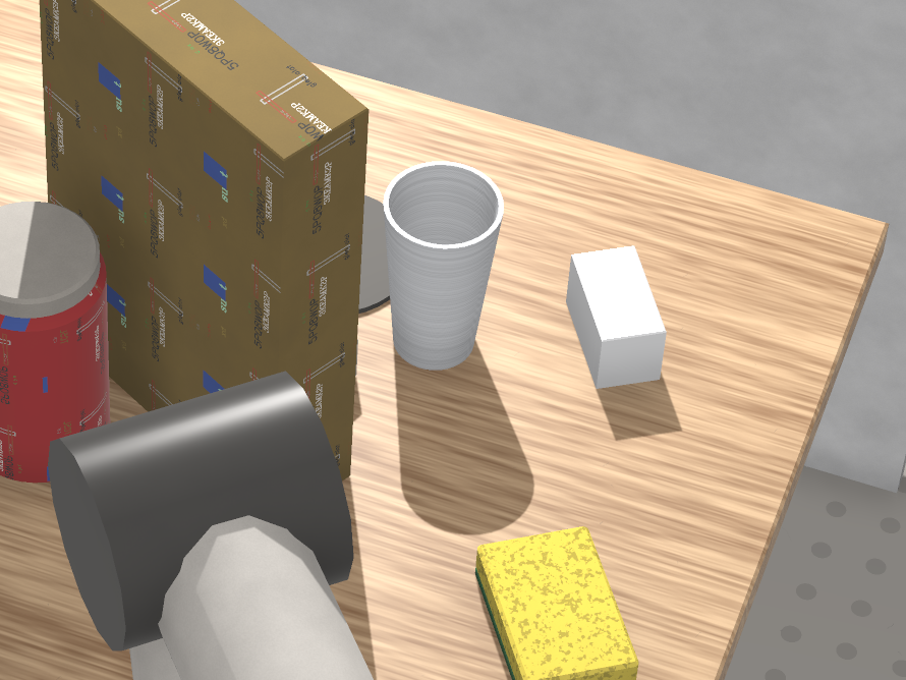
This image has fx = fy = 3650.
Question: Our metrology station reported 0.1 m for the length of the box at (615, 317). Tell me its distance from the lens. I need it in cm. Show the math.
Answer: True size = 10.0 cm (as stated)
Endpoints: (593, 251), (638, 382)
Size in pixels = sqrt((638 - 593)^2 + (382 - 251)^2) = 139 px
Distance = focal length * true size / size in pixels = 3650 * 10.0 / 139 = 262.6 cm
